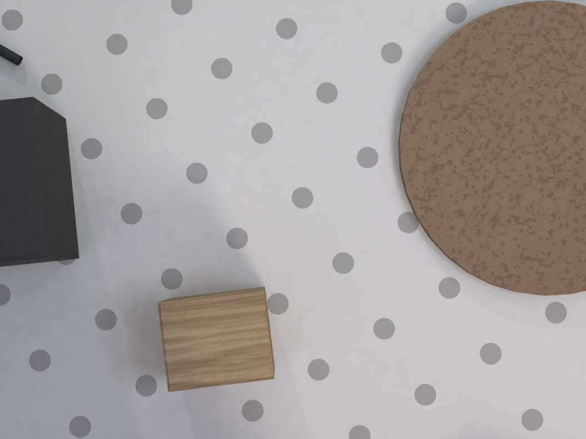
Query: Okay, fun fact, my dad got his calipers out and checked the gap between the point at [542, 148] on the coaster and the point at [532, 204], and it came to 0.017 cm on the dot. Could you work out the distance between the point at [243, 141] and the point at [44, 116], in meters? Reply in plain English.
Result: Estimated: 0.06 m.
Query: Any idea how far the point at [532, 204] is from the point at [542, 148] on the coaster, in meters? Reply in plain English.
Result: 0.017 cm can't be right. It looks like about 0.017 m.
